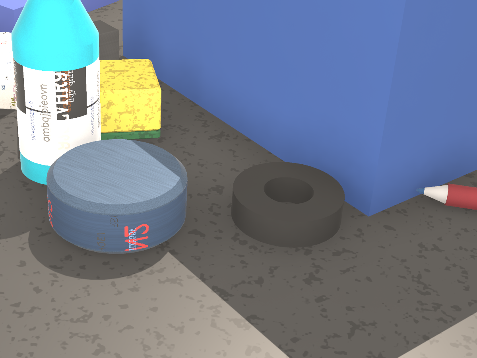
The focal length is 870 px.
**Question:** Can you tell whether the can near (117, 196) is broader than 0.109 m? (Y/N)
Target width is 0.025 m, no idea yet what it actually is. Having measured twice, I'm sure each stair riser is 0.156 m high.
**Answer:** N

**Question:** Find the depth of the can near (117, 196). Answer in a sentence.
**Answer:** In camera coordinates, the can near (117, 196) has a depth of 0.504 m.

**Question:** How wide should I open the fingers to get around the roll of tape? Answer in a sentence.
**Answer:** The roll of tape has a width of 0.069 m.

